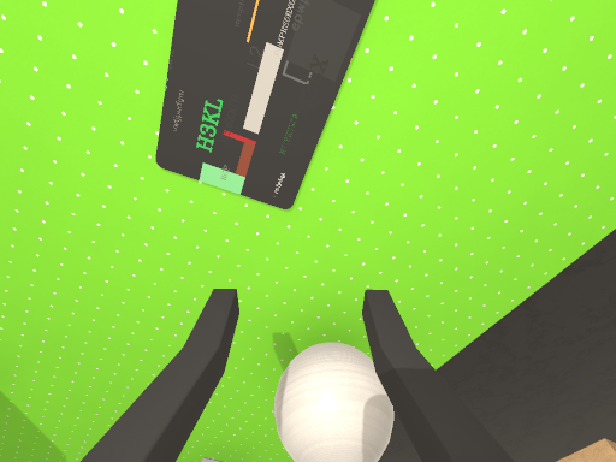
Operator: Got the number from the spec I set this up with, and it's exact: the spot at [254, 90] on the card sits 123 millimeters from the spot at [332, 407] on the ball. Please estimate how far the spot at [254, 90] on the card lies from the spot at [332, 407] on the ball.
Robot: It comes to 123 millimeters.
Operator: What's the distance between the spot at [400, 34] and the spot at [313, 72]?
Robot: Straight line: 29 millimeters.
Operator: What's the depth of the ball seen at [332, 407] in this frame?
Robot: That's 122 millimeters.
